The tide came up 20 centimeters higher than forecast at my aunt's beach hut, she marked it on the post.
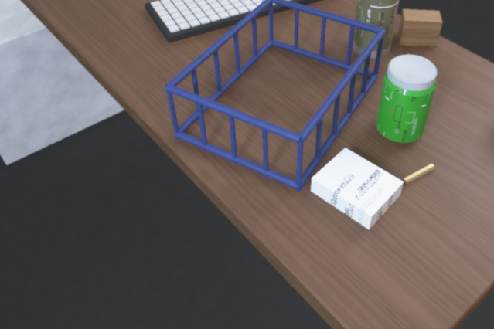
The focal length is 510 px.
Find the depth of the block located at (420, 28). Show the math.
True span ~ 6.9 cm
Opposite edges: (399, 27), (440, 29)
Span in the image = sqrt((440 - 399)**2 + (29 - 27)**2) = 41 px
Depth = focal length * true span / span in the image = 510 * 6.9 / 41 = 85.8 cm
